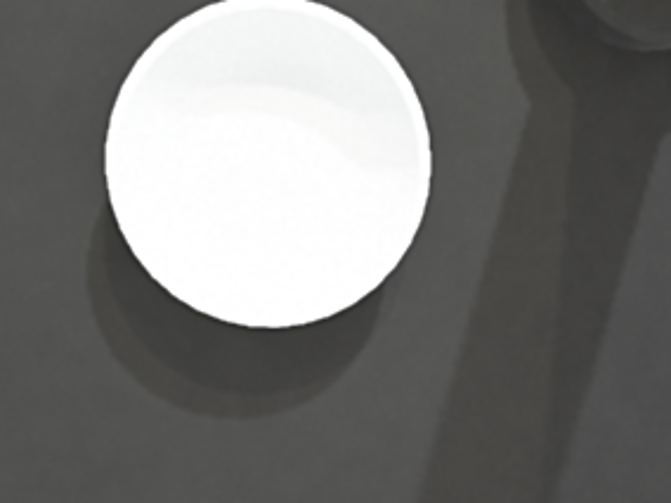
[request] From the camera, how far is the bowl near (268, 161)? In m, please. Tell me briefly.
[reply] Depth: 0.286 metres.
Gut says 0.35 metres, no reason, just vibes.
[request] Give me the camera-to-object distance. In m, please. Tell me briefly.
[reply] The depth is 0.286 metres.
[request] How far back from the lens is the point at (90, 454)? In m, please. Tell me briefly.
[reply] I'd estimate 0.295 metres.
